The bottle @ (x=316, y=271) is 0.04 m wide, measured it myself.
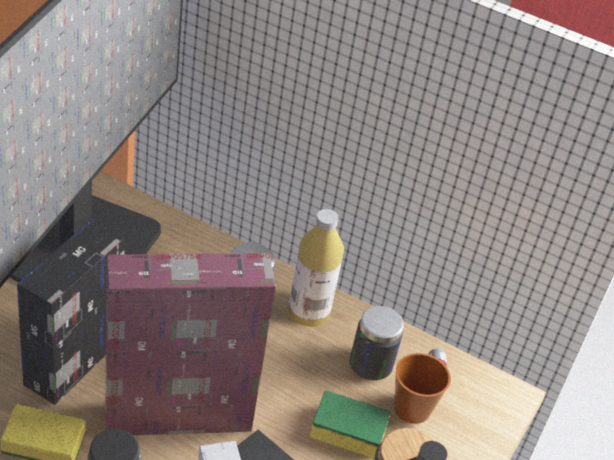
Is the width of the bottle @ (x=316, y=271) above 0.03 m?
Yes

